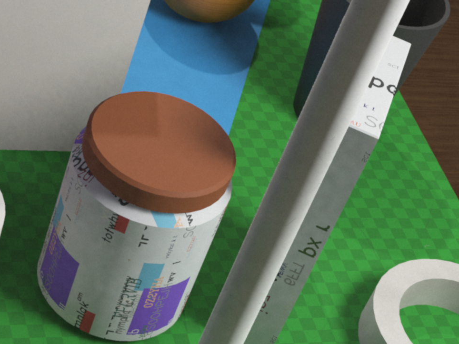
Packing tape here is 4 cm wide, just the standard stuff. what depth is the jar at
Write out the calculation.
Actual span ≈ 8.2 cm
Opposite edges: (59, 191), (211, 241)
Apparent span = √((211 - 59)² + (241 - 191)²) = 160 px
Focal length ≈ 1330 px
Distance = focal length · actual span / apparent span = 1330 · 8.2 / 160 = 68.2 cm
